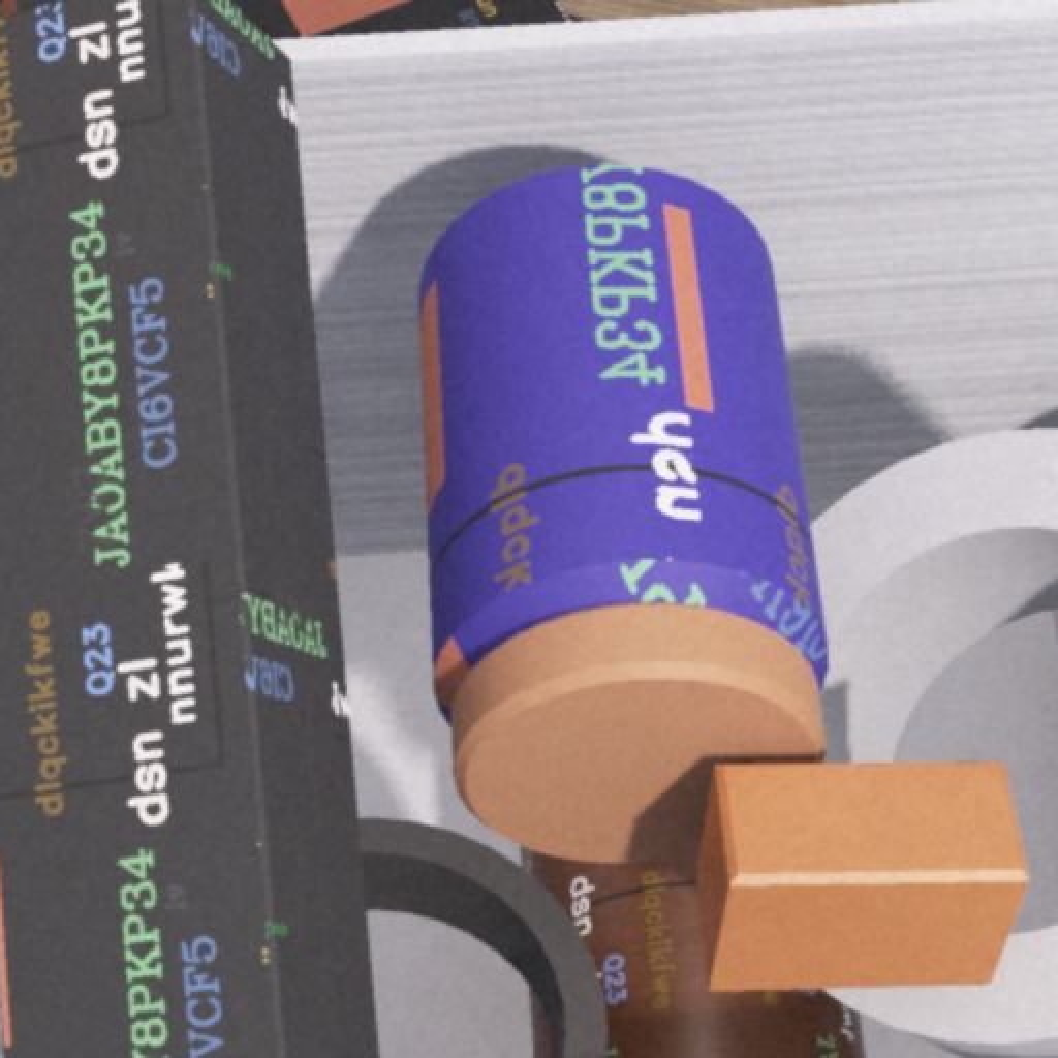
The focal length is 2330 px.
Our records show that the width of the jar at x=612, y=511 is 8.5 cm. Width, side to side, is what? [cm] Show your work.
Actual size ≈ 8.5 cm (as stated)
So the width is 8.5 cm.
